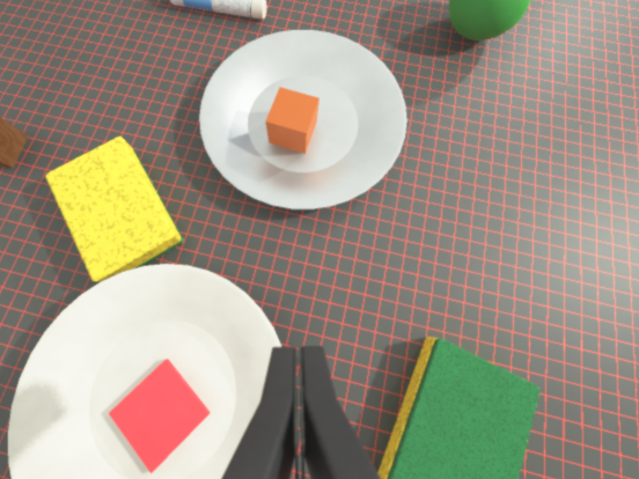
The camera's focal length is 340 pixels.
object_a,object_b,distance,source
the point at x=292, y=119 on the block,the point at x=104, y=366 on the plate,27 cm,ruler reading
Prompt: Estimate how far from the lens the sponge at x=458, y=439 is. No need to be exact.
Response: 27 cm

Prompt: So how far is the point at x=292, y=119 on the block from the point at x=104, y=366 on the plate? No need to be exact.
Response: 27 cm

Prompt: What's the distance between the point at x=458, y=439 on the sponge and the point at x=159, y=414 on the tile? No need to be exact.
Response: 23 cm

